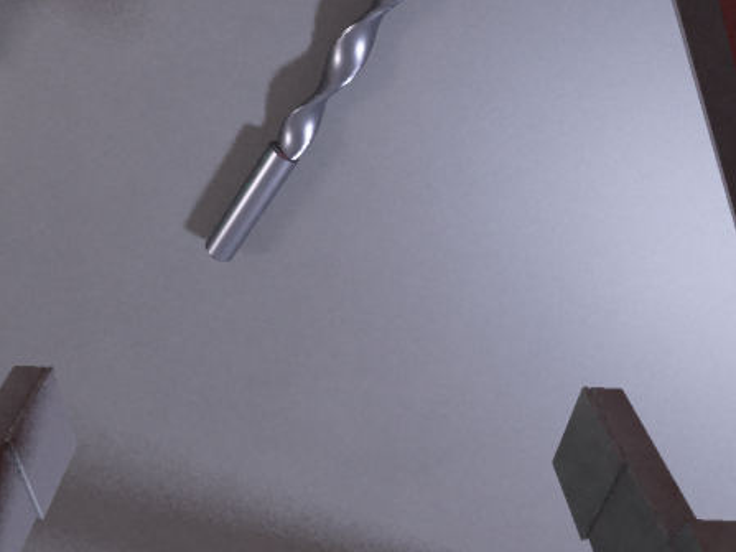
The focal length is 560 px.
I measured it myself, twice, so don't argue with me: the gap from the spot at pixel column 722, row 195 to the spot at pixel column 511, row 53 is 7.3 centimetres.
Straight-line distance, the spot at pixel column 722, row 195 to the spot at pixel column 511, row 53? 7.3 centimetres.
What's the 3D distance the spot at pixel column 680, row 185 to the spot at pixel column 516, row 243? 4.4 centimetres.
